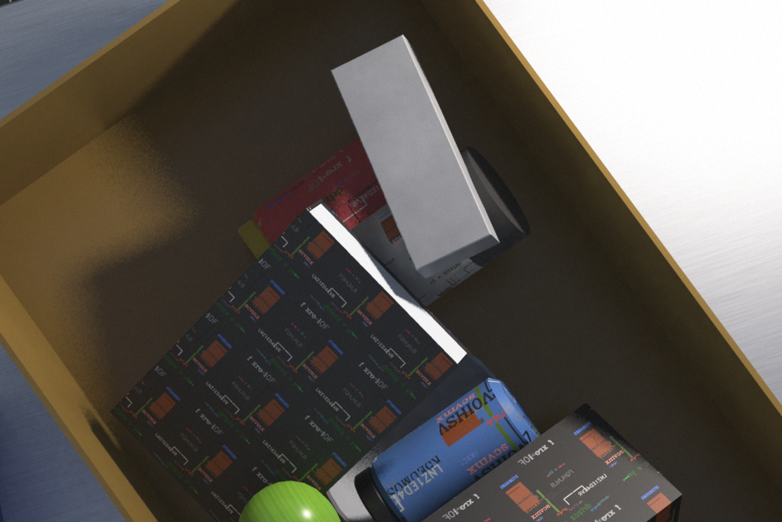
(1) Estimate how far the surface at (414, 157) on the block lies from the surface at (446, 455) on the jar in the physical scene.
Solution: Approximately 0.22 m.
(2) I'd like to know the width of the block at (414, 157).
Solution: The block at (414, 157): about 0.06 m.
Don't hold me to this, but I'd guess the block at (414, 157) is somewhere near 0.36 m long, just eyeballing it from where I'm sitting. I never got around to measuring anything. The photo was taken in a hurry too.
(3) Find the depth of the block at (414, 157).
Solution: Looks like 1.43 m.
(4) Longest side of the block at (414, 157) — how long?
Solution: About 0.16 m.
